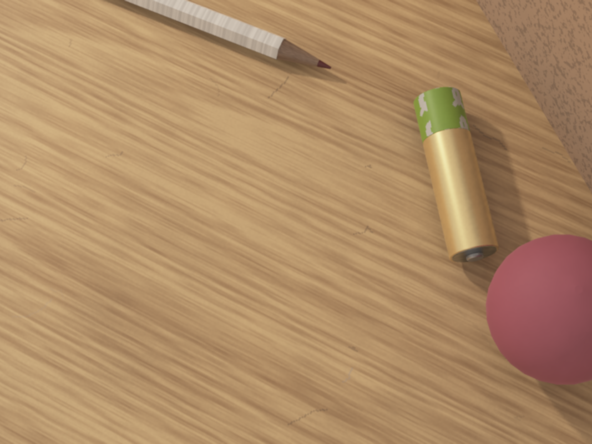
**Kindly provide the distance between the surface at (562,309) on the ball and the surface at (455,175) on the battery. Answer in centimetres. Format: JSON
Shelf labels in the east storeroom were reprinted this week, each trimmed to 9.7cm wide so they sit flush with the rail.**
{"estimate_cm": 5.6}

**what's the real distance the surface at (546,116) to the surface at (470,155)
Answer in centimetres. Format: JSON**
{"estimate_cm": 3.3}

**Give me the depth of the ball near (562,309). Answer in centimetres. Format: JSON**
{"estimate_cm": 26.1}

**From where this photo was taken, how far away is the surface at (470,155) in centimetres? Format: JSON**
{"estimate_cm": 30.3}

